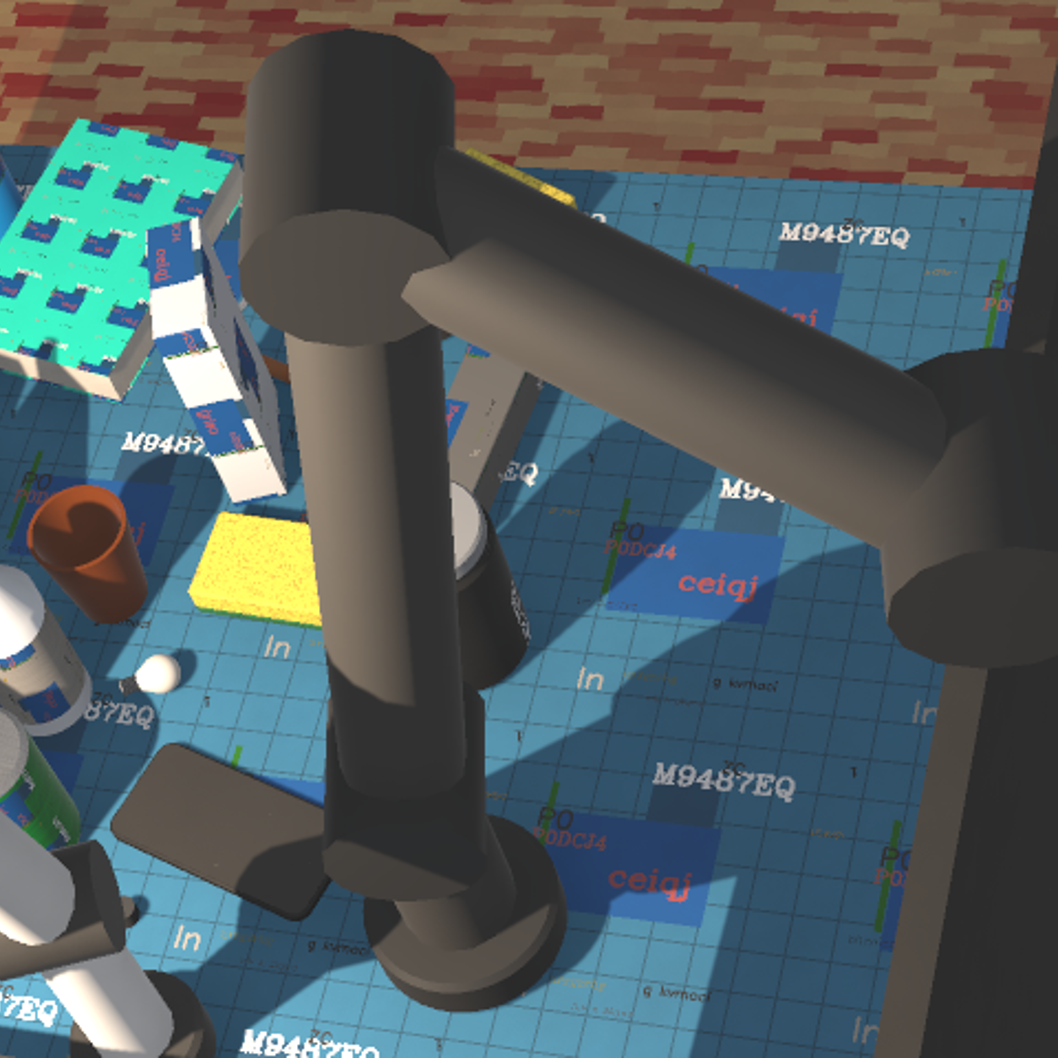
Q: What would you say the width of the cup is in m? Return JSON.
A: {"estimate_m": 0.09}
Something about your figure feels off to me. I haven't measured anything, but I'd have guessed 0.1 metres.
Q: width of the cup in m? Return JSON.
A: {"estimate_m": 0.09}
